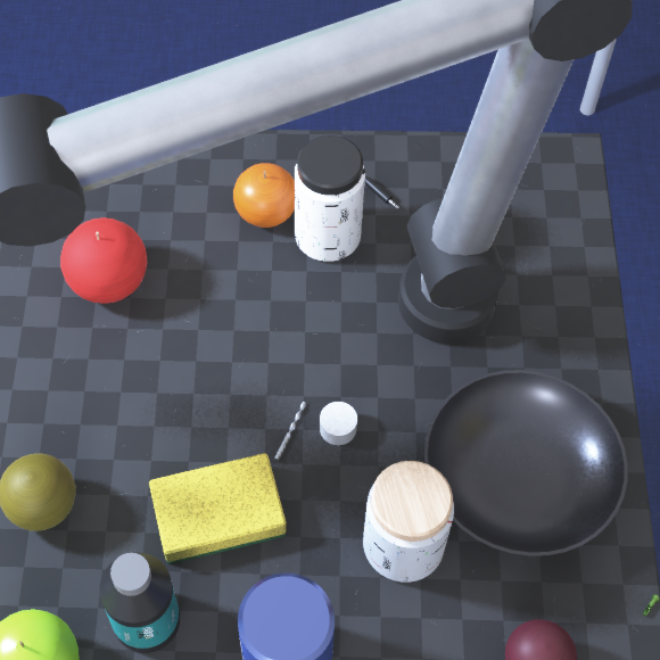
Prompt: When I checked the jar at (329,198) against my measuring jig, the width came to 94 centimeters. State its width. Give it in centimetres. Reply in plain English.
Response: That 94 centimeters doesn't fit this picture. I'd estimate 6.2 centimeters.

